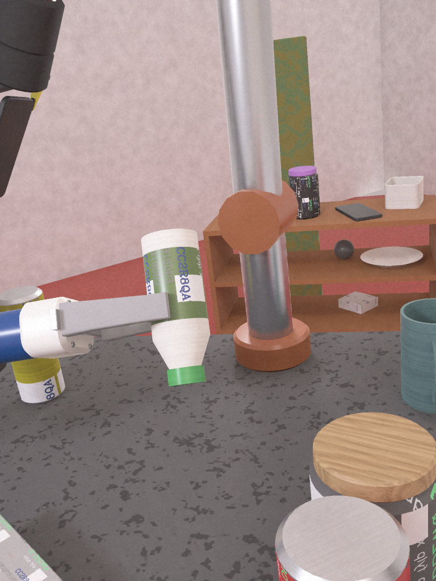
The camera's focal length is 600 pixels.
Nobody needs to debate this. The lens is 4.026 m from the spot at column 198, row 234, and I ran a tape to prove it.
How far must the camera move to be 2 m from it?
It works out to 2.026 m.

